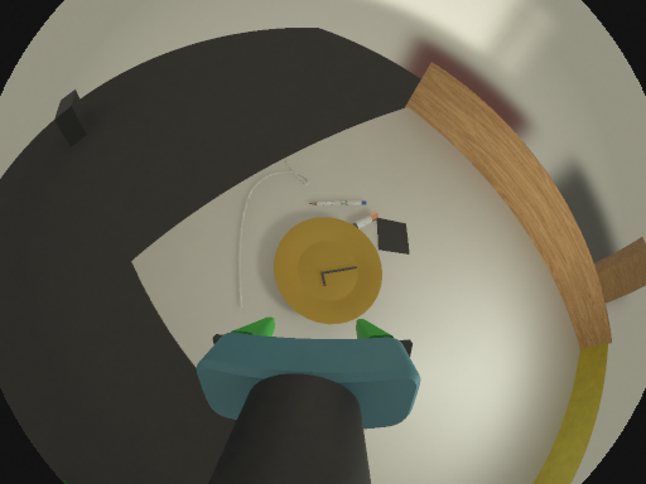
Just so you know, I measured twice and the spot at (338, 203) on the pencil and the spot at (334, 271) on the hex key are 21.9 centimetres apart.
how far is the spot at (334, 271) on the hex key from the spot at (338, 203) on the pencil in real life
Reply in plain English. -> No need to estimate: it's 21.9 centimetres.
